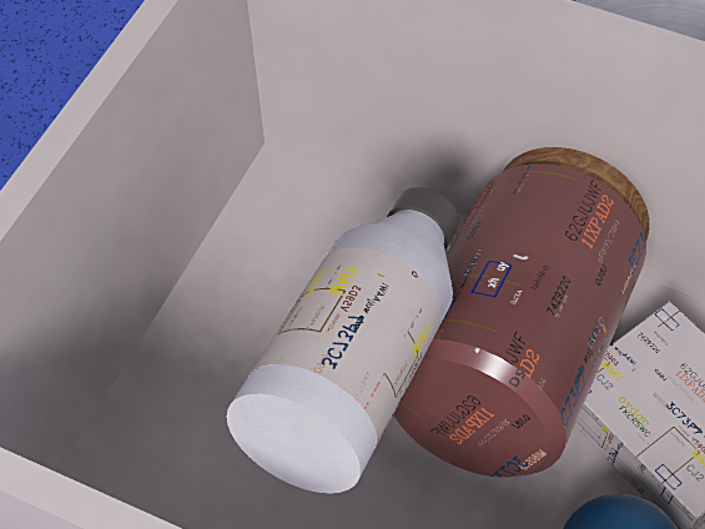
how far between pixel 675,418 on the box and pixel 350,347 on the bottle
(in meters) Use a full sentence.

Measured in 3D, the distance from pixel 675,418 on the box to pixel 350,347 on the bottle is 0.204 m.

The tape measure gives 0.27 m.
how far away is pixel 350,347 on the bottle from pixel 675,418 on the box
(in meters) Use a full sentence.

The direct distance between pixel 675,418 on the box and pixel 350,347 on the bottle works out to 0.27 m.

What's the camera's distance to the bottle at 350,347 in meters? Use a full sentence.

The range from the camera to the bottle at 350,347 is 0.604 m.

